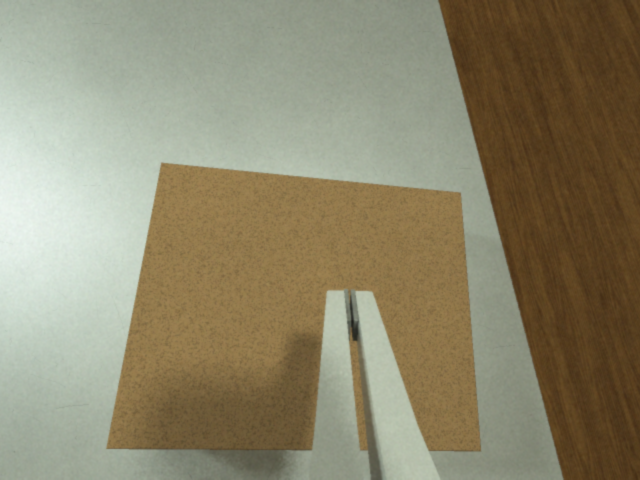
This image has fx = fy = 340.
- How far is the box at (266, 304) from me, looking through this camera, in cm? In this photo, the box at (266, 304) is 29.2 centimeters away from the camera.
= 29.2
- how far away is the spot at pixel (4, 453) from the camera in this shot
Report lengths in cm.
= 31.2
